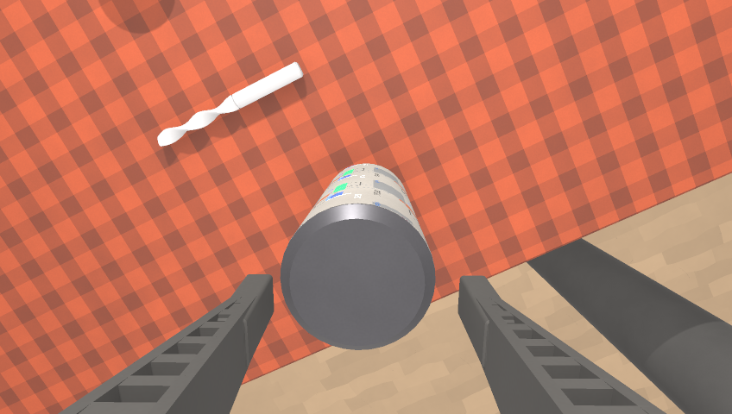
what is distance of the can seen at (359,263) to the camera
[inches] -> 5.3
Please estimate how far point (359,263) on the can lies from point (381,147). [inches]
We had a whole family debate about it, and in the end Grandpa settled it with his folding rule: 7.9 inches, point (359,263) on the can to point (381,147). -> 7.9
